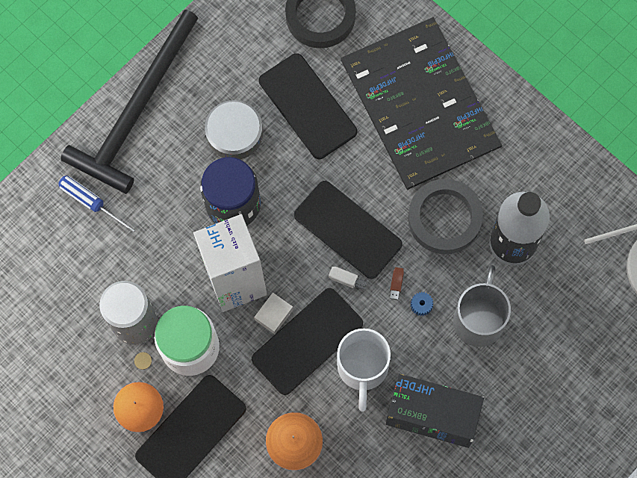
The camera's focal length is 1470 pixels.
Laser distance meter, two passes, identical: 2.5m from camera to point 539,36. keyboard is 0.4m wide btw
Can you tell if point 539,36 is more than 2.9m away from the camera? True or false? false
